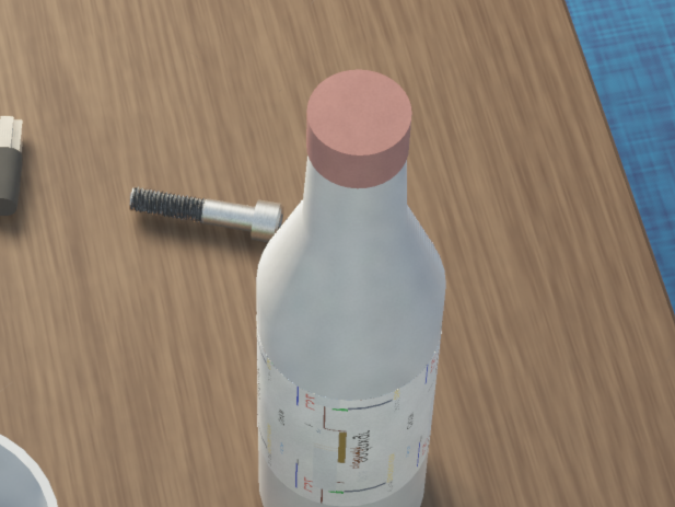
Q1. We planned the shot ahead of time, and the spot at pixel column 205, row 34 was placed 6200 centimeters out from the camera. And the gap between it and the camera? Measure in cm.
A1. I think there's been a mix-up: it looks like 103 centimeters, not 6200 centimeters.

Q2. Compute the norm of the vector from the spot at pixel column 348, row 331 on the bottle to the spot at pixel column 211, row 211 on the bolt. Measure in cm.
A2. 19.8 centimeters

